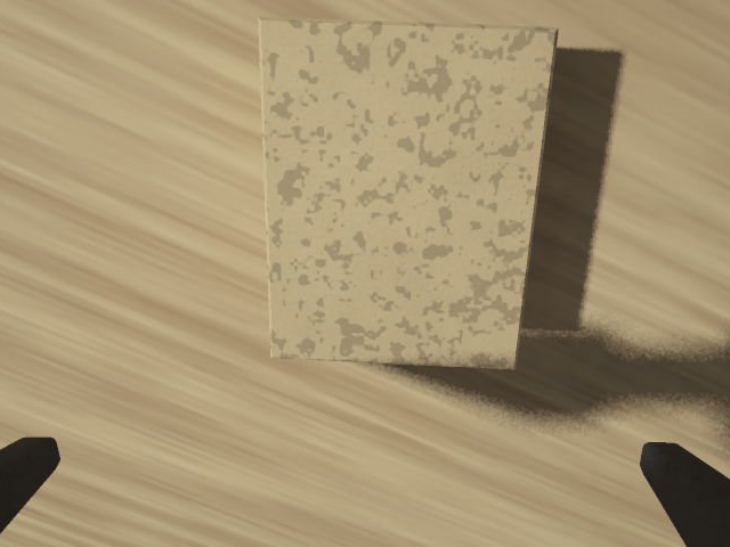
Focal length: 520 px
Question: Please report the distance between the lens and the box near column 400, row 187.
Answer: 11 cm

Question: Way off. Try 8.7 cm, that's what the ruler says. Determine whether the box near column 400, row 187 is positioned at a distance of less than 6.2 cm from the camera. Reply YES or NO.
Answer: NO

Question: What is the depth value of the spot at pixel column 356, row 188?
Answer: 8.8 cm

